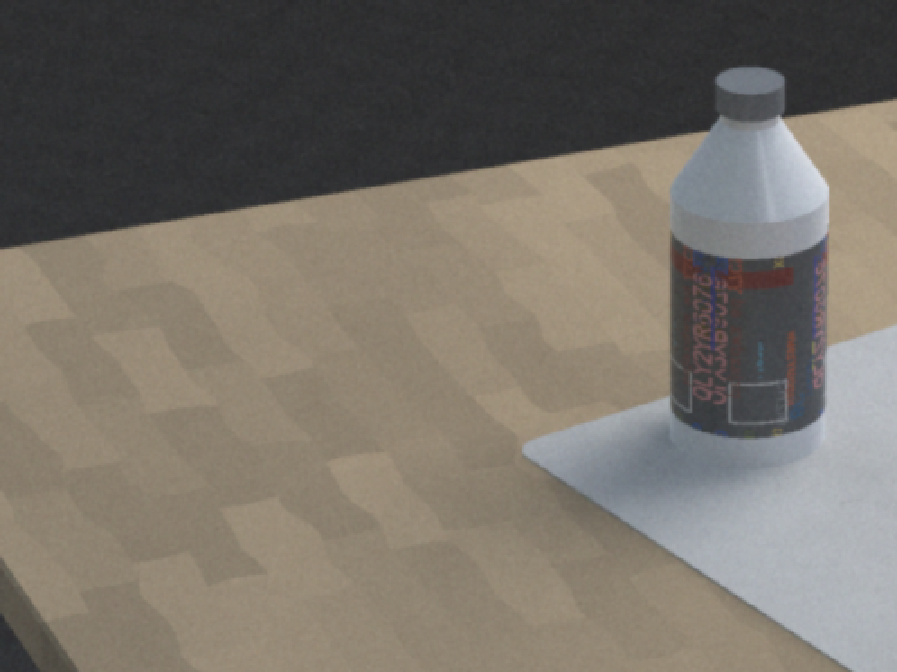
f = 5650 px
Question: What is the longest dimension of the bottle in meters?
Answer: 0.18

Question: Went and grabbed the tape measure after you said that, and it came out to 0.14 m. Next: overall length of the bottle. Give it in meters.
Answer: 0.14

